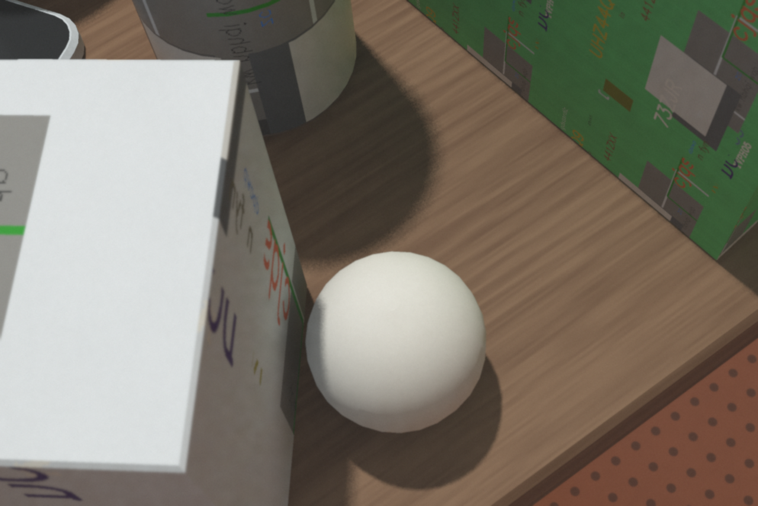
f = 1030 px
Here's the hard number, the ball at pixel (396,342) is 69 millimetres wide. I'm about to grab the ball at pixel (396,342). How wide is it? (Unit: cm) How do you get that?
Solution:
Physical span = 6.9 cm (given)
Answer: 6.9 cm
